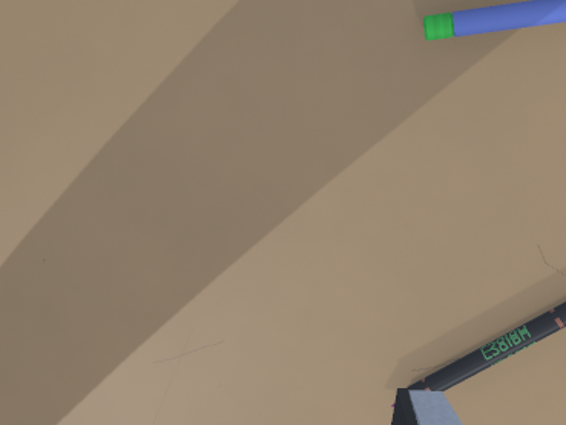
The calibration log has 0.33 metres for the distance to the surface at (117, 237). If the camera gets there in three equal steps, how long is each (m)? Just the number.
0.11
